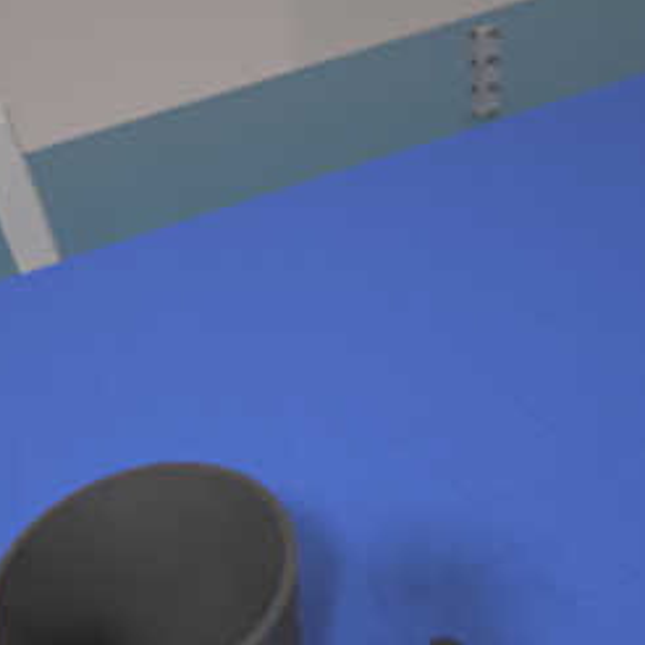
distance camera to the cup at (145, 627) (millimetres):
233
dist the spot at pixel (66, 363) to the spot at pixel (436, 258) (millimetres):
265
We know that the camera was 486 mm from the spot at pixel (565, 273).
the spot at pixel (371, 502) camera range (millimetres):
330
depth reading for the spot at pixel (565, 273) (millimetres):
486
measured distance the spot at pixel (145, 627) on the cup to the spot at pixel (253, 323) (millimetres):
278
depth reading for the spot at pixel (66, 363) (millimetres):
483
